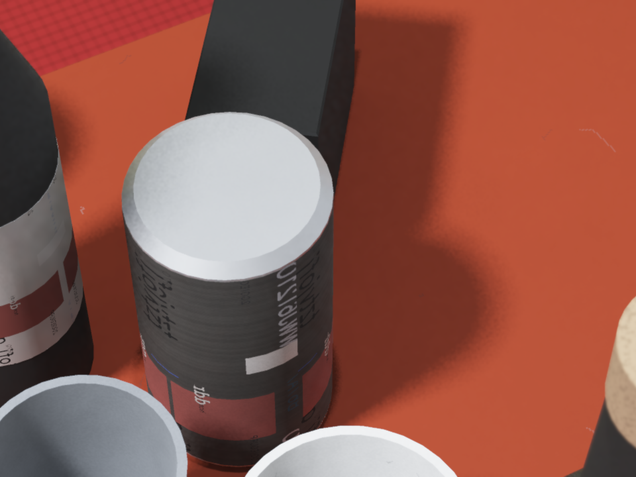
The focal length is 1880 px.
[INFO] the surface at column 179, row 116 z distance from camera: 75.7 cm
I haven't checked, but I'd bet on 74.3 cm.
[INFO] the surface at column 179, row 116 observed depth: 75.7 cm
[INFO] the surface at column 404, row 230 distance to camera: 72.3 cm
